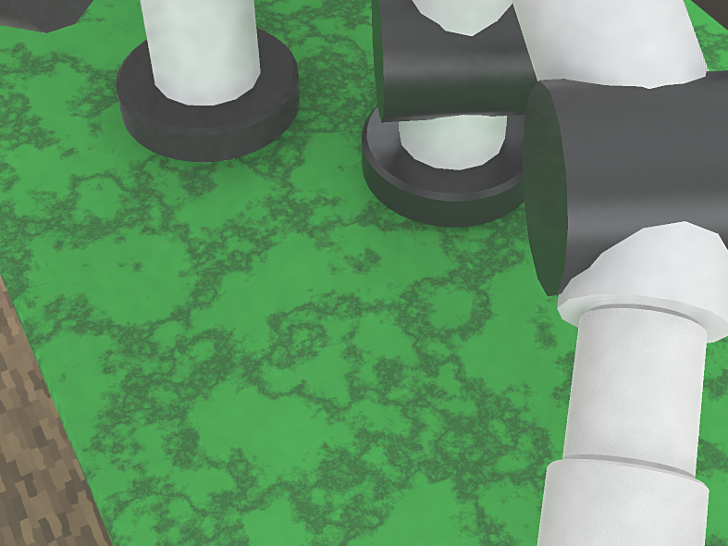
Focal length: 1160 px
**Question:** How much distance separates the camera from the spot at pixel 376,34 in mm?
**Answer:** approximately 811 millimetres

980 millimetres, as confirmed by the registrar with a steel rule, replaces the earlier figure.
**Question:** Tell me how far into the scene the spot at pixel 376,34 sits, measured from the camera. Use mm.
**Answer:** 980 millimetres

